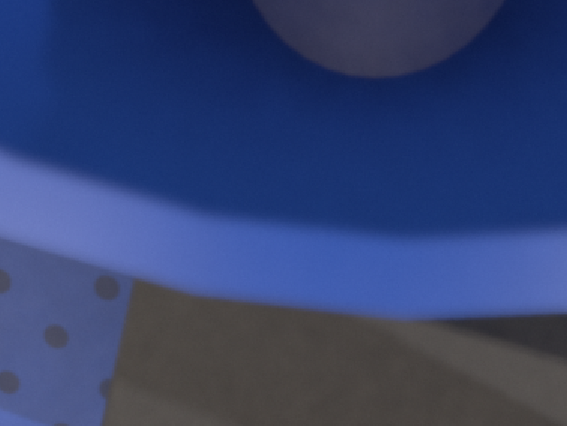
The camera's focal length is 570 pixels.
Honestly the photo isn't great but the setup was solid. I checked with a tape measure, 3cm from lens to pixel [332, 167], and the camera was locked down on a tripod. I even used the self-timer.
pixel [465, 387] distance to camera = 7cm
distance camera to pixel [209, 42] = 7cm
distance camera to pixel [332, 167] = 3cm
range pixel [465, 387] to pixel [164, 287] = 4cm
